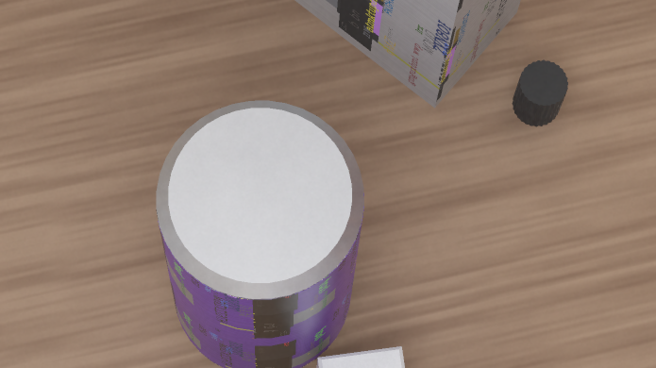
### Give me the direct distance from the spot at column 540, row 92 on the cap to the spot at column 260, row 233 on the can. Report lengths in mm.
167 mm.

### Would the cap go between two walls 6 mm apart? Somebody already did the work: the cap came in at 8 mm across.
No.

